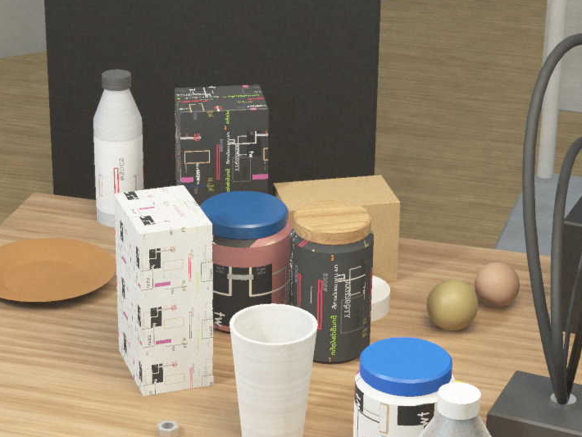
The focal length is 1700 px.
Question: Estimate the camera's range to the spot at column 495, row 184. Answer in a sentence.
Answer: In camera coordinates, the spot at column 495, row 184 has a depth of 13.6 feet.

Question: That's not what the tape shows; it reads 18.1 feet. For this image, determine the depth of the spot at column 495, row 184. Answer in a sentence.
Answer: The distance from the camera to the spot at column 495, row 184 is 18.1 feet.

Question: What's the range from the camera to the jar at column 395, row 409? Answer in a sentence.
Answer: The jar at column 395, row 409 has a depth from the camera of 5.7 feet.

